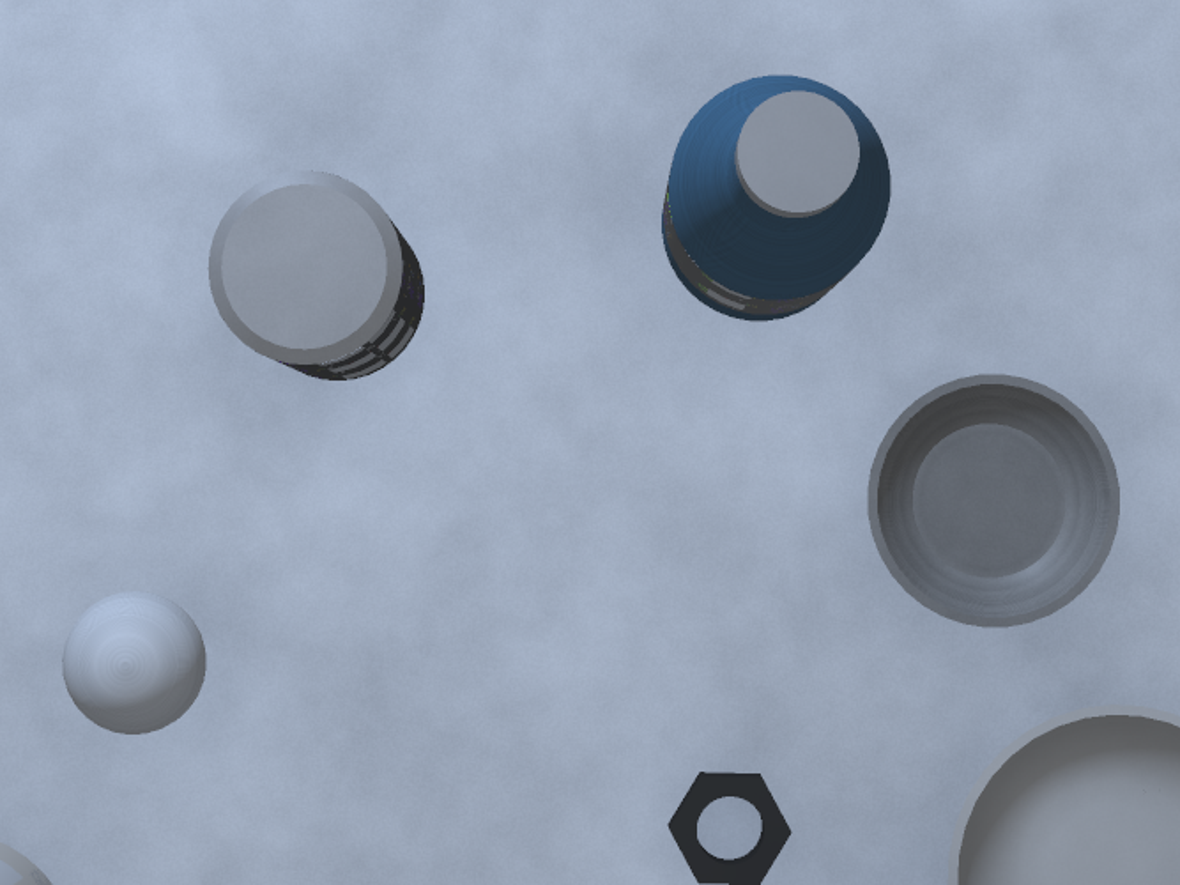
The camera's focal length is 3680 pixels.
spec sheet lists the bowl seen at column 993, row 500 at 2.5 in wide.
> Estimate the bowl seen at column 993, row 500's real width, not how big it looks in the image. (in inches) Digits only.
2.5
